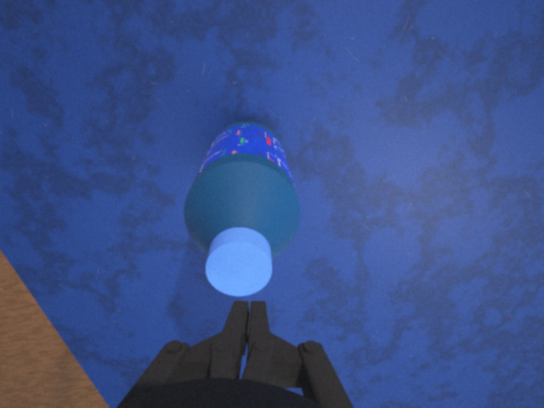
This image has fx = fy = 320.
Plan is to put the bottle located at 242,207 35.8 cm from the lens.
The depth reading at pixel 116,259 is 33.6 cm.
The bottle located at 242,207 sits 15.9 cm from the camera.
